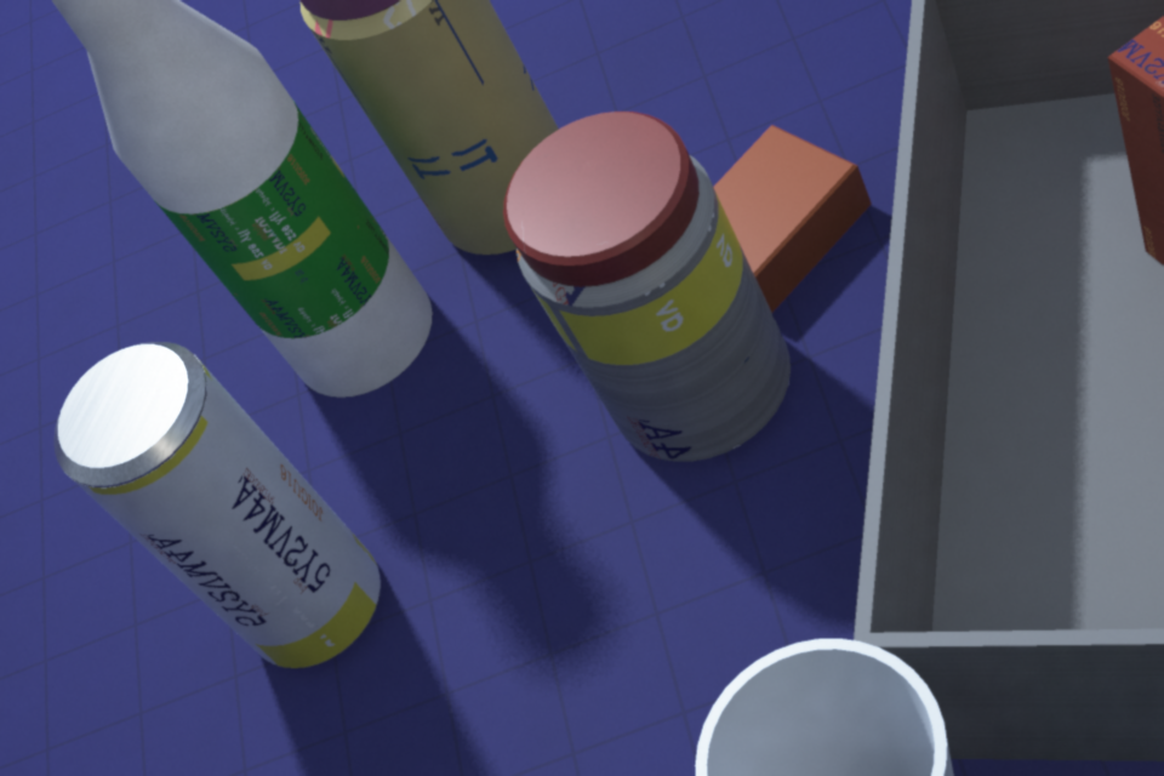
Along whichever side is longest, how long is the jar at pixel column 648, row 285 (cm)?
12.6 cm
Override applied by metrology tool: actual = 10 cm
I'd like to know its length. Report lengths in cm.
10 cm
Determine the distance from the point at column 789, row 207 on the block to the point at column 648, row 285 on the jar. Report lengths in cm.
9.3 cm
